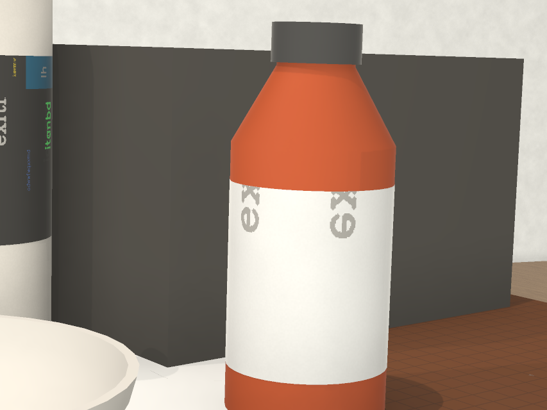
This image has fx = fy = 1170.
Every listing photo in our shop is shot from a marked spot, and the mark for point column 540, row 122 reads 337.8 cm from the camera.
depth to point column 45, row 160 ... 34.4 cm
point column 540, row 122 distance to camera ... 337.8 cm
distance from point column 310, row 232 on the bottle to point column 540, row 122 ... 321.8 cm
